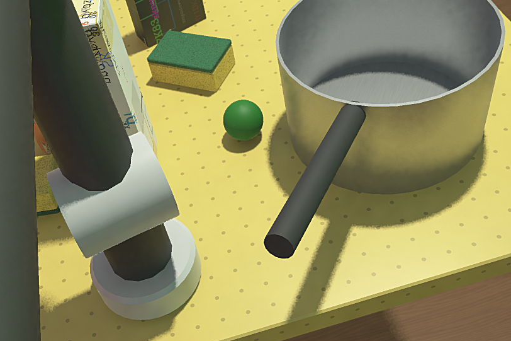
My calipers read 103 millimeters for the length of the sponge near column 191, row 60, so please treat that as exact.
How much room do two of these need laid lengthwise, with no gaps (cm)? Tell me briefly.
It works out to 20.6cm.
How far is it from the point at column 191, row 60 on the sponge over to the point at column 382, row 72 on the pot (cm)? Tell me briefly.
It comes to 22.6cm.
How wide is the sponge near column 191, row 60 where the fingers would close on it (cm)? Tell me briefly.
6.8cm wide.
